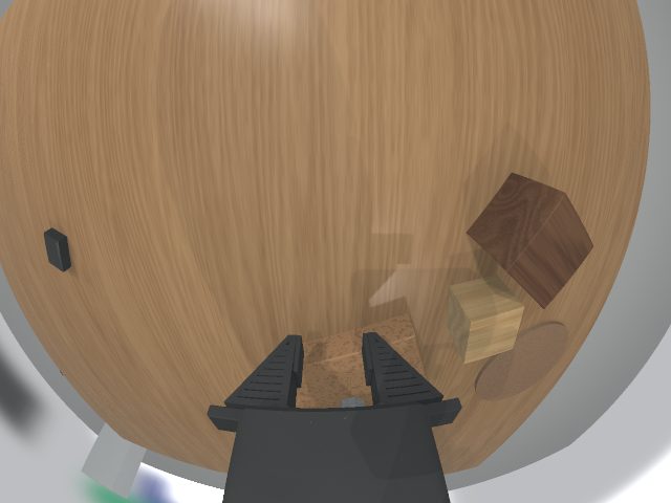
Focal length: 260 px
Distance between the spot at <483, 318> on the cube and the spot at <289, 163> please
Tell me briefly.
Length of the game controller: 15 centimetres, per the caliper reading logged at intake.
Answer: About 12 centimetres apart.
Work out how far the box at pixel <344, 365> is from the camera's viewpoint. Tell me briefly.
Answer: Around 14.4 centimetres.
